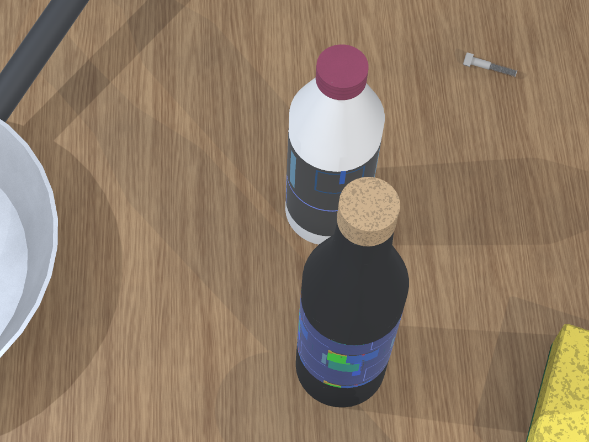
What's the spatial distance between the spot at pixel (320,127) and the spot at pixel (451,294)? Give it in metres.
0.176
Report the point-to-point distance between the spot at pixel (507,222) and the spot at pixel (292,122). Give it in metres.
0.2
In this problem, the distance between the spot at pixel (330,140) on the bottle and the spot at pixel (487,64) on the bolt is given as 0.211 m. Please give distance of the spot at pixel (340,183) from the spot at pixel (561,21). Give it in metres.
0.258
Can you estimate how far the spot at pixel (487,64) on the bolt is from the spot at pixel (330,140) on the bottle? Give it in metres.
0.211
